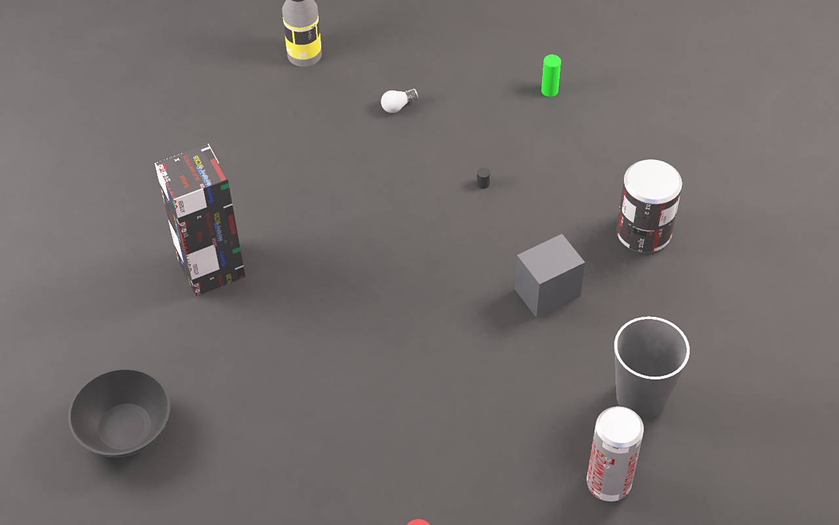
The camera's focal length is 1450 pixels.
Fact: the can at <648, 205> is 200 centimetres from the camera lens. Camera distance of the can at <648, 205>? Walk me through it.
Distance from the camera ≈ 200.0 cm (given)
No estimate is needed, so the answer is 200.0 cm.
